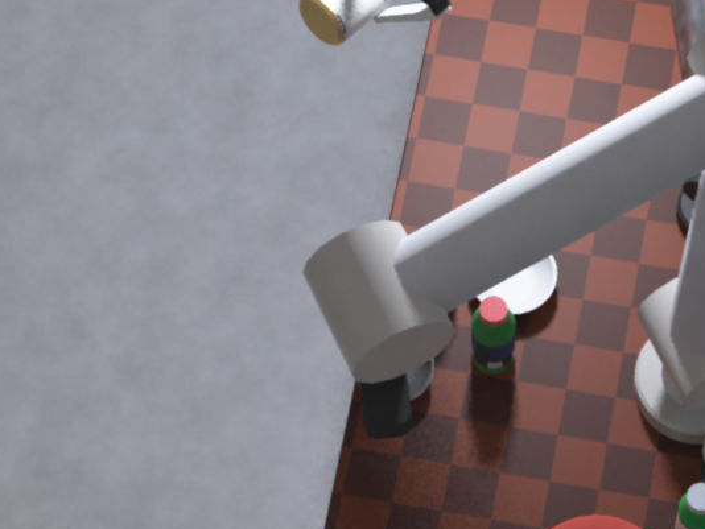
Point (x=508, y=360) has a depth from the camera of 3.78 m.
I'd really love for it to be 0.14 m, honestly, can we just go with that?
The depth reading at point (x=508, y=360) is 3.78 m.
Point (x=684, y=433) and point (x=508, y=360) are 0.21 m apart.
